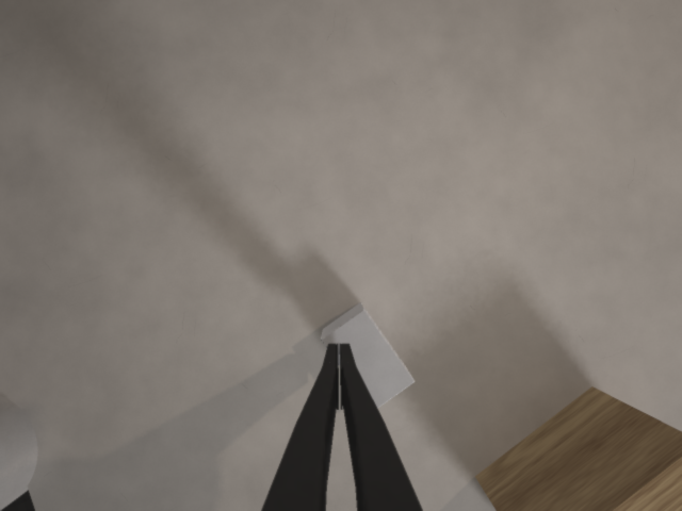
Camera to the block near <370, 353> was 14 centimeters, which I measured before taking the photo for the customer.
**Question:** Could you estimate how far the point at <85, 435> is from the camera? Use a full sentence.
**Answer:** The camera sees the point at <85, 435> at a depth of 15.9 centimeters.

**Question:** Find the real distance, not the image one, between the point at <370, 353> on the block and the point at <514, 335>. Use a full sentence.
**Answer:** A straight line from the point at <370, 353> on the block to the point at <514, 335> would be 9.8 centimeters long.

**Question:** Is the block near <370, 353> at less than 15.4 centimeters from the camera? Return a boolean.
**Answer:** true

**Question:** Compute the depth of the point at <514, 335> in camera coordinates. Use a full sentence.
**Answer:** Seen from the camera, the point at <514, 335> lies at a depth of 16.3 centimeters.

